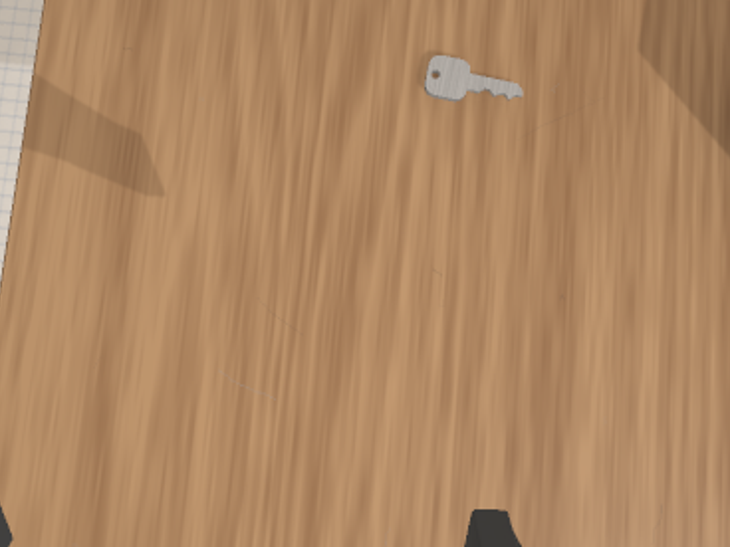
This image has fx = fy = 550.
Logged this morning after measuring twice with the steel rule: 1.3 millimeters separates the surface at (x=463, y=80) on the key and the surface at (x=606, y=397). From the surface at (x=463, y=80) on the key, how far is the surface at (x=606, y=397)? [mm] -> It looks closer to 147 millimeters, so I'd double-check that 1.3 millimeters.
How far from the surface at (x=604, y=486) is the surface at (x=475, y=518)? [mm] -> 132 millimeters.
